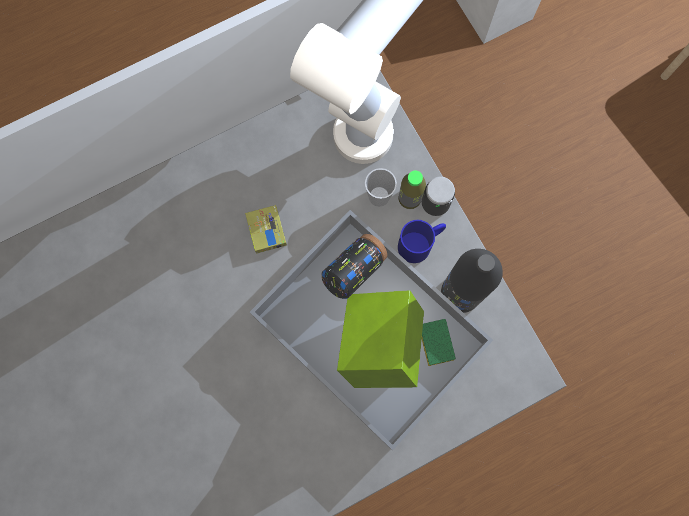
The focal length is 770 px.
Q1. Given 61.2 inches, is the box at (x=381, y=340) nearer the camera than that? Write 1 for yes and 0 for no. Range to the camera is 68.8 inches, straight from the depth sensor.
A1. 0.

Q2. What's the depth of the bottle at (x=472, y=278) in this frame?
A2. 64.5 inches.

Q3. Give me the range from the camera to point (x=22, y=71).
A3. 130 inches.

